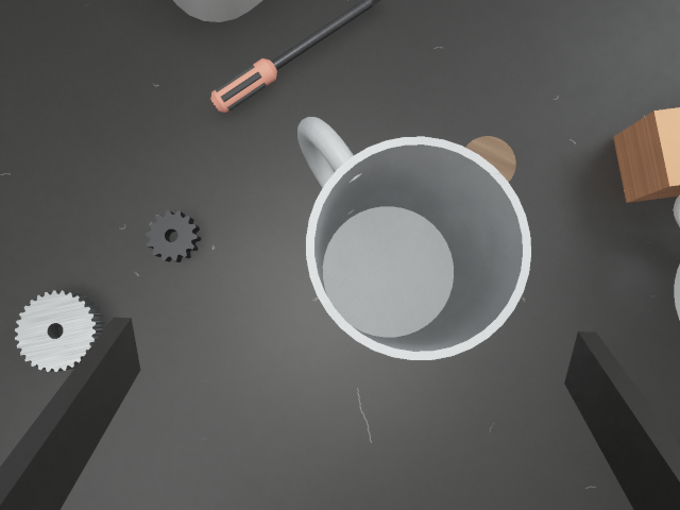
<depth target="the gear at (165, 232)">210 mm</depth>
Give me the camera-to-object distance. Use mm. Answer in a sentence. The gear at (165, 232) sits 210 mm from the camera.
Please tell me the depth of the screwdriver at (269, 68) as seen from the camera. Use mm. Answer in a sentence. The screwdriver at (269, 68) has a depth from the camera of 214 mm.
